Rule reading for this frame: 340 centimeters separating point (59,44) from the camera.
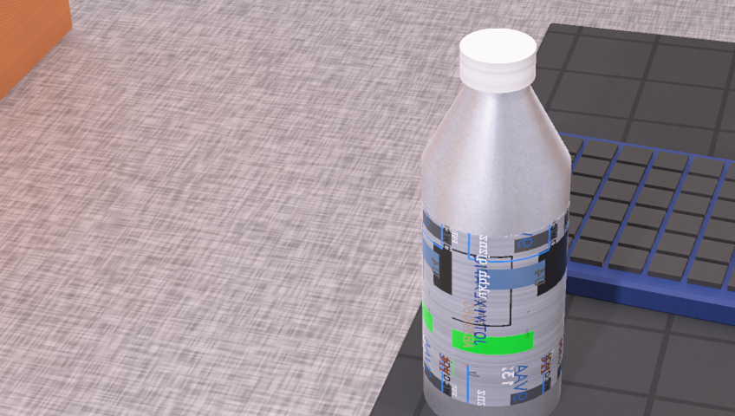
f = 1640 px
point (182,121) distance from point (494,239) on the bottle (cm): 236
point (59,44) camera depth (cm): 340
